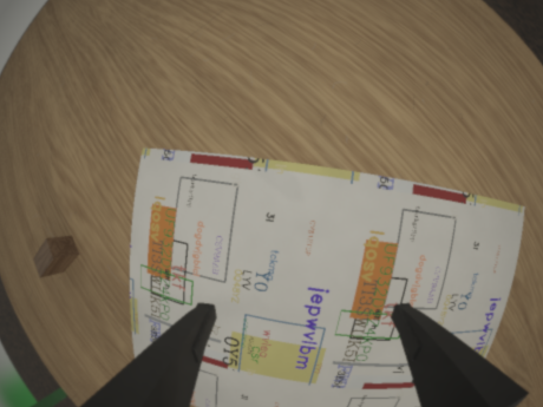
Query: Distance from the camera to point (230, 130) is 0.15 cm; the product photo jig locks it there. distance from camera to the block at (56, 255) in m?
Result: I'd say 0.145 m.
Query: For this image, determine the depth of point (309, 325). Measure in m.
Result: It's 0.14 m away.
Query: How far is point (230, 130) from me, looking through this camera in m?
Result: I think there's been a mix-up: it looks like 0.15 m, not 0.15 cm.
